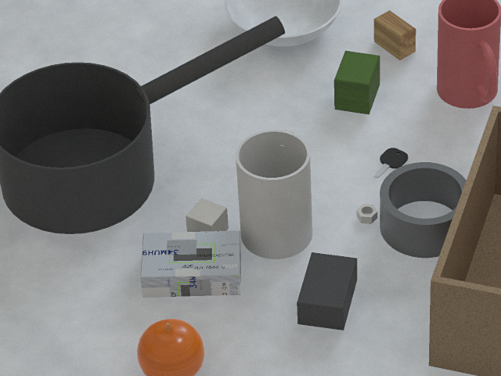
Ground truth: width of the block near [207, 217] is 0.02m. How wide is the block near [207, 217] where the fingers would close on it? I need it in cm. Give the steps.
Physical size = 2.0 cm (your figure)
So the width is 2.0 cm.
